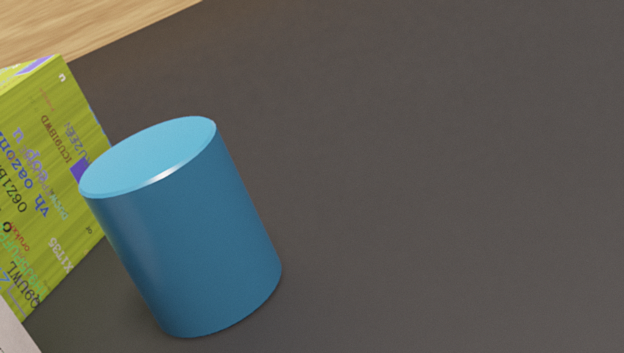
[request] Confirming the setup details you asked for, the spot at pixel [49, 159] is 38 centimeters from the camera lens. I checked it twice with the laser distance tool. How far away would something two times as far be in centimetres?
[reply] 76 centimeters
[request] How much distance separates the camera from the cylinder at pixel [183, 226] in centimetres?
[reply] around 27 centimeters
